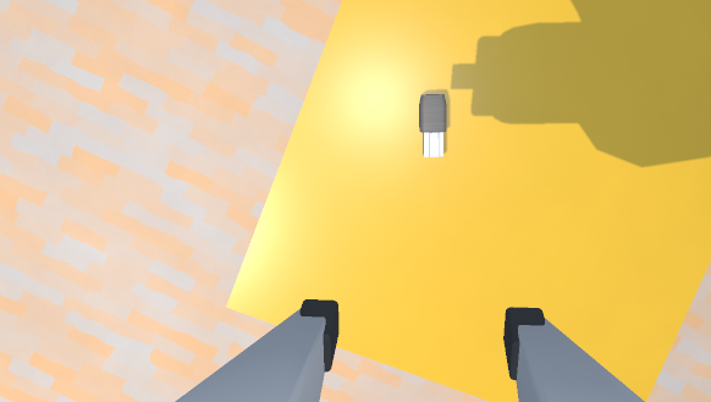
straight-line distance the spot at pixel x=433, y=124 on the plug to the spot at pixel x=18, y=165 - 248 mm
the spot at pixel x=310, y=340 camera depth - 167 mm
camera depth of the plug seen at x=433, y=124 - 406 mm
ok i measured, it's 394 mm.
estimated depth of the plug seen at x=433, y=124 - 394 mm
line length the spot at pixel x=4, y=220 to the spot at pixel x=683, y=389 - 427 mm
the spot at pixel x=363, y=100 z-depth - 402 mm
